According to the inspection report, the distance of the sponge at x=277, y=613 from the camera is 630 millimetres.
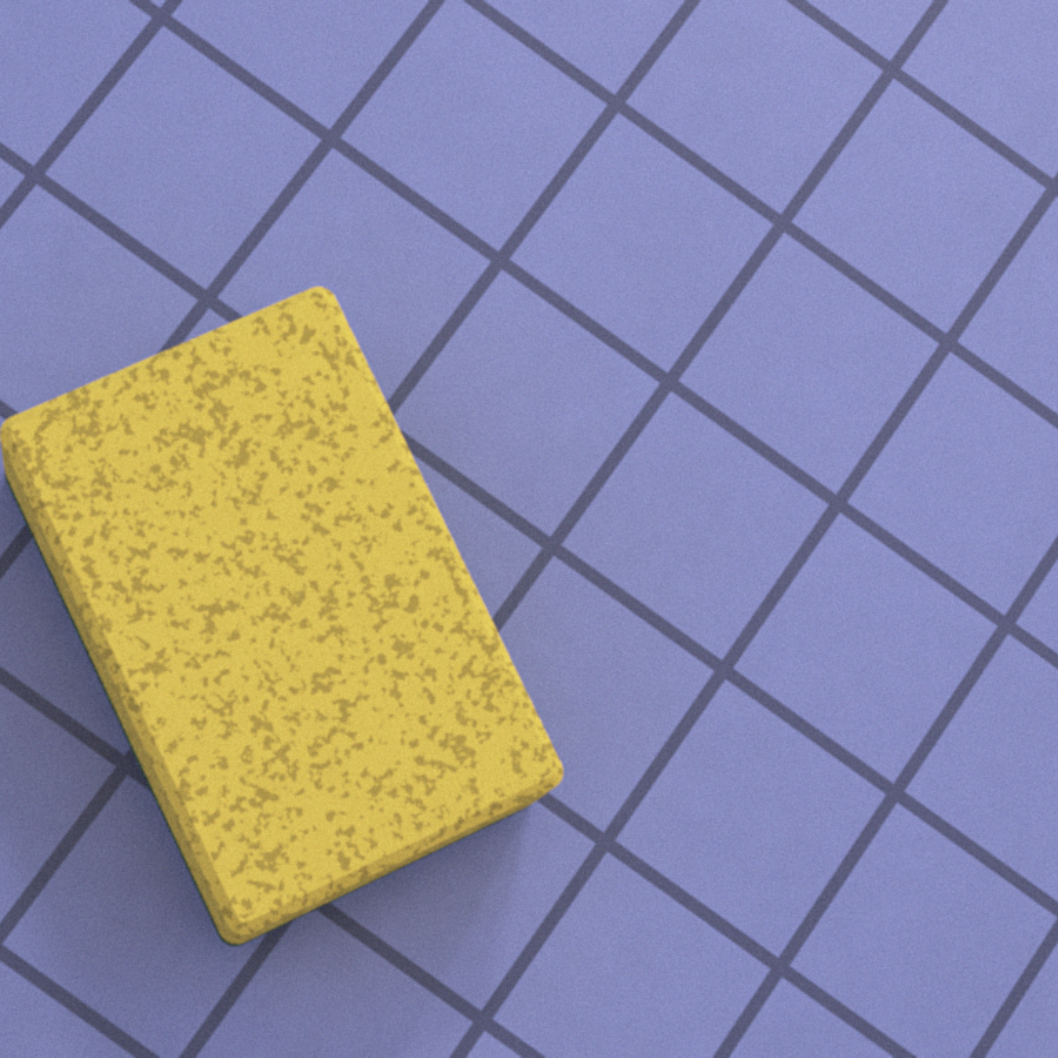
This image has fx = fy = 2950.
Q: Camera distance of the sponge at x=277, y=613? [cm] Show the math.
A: Distance ~ 63.0 cm, as given
So the depth is 63.0 cm.
